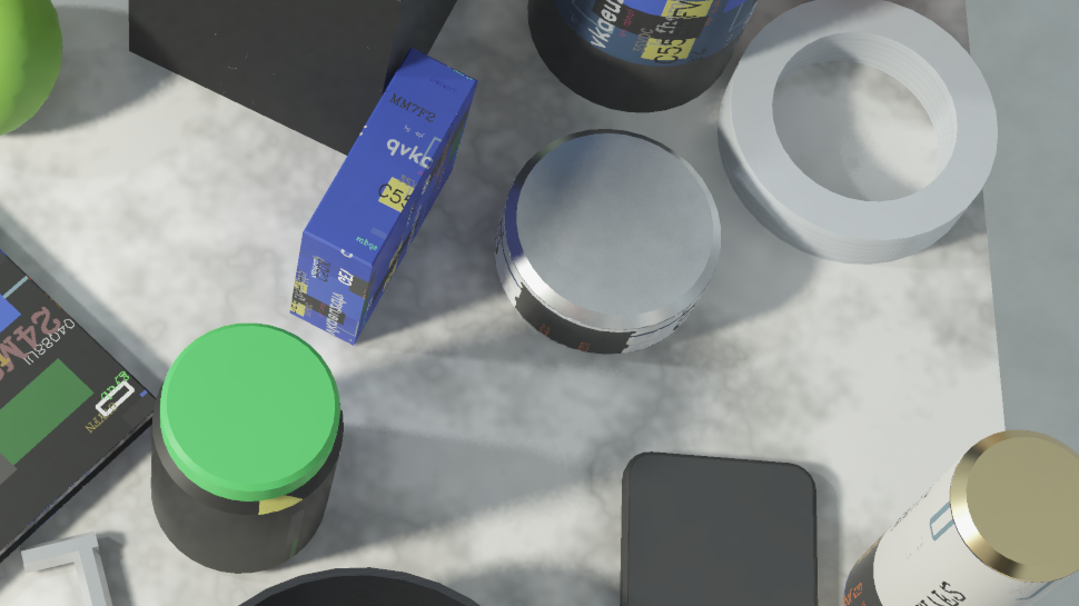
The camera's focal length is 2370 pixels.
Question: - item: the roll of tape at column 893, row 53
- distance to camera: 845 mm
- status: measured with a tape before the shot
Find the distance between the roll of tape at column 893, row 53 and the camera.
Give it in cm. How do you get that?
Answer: Distance = 84.5 cm (given)
Answer: 84.5 cm
